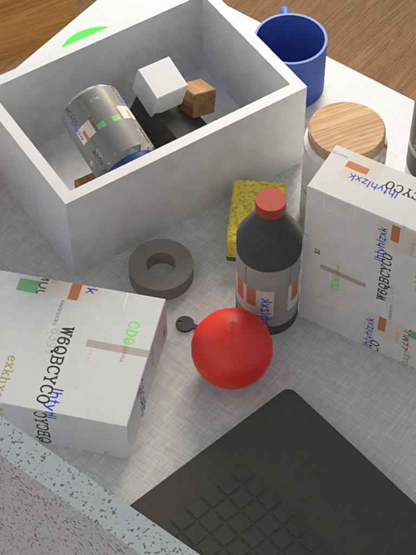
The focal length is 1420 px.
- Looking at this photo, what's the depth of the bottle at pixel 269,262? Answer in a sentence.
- The distance from the camera to the bottle at pixel 269,262 is 1.39 metres.
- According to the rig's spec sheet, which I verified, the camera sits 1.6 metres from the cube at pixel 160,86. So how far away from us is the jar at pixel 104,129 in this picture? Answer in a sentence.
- The camera sees the jar at pixel 104,129 at a depth of 1.55 metres.
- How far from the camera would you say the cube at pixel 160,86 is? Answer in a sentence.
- The depth at the cube at pixel 160,86 is 1.6 metres.
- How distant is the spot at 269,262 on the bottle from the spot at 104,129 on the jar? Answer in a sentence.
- The direct distance between the spot at 104,129 on the jar and the spot at 269,262 on the bottle works out to 0.26 metres.
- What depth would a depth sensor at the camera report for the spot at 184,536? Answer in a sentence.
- The spot at 184,536 sits 1.38 metres from the camera.
